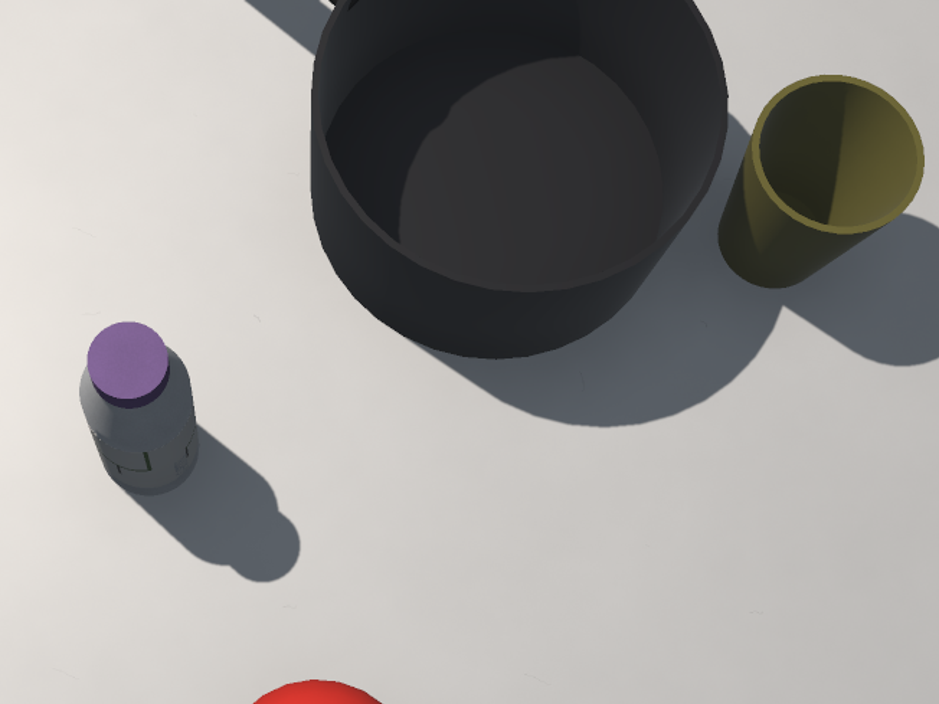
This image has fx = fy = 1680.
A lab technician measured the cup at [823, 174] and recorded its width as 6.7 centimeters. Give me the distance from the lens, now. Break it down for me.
Physical span ≈ 6.7 cm (given)
Edges: (763, 109), (855, 244)
Span in pixels = √((855 − 763)² + (244 − 109)²) = 163 px
Distance from the camera = focal length × physical span ÷ span in pixels = 1680 × 6.7 ÷ 163 = 69.1 cm
